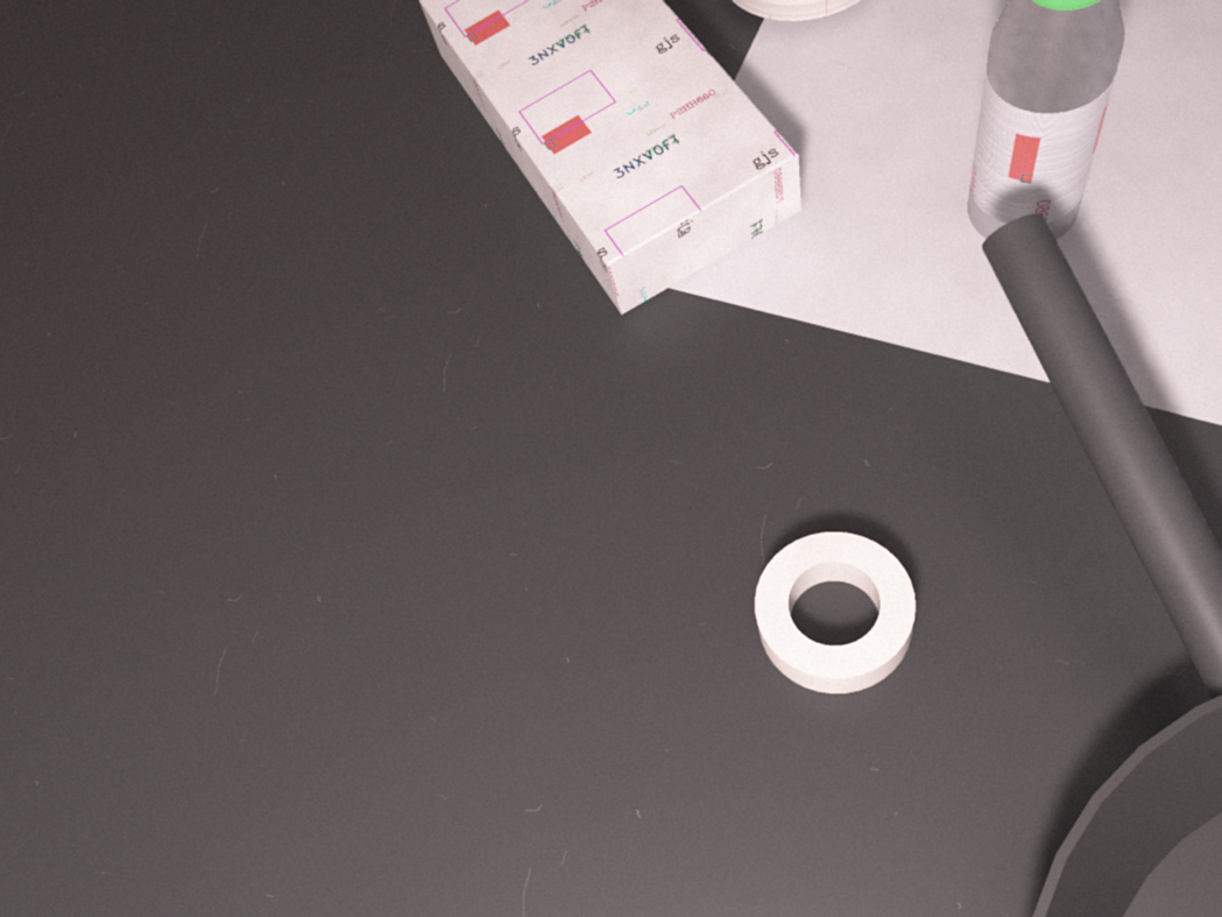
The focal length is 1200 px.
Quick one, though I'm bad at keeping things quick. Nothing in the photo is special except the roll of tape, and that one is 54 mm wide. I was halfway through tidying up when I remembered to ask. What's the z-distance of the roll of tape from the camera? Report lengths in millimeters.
434
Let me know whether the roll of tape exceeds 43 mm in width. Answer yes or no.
Yes.
